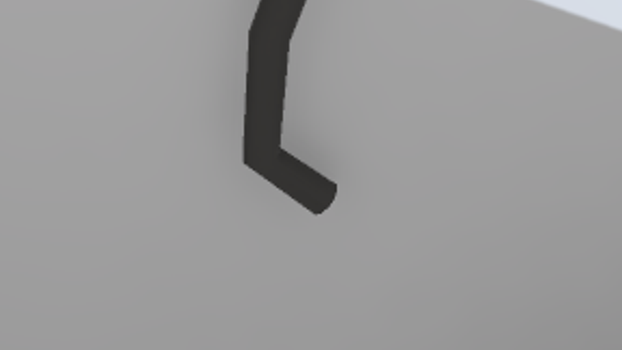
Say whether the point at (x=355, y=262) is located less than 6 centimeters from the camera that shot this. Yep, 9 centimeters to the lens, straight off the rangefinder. no
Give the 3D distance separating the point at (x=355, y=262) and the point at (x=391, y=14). about 2.2 centimeters
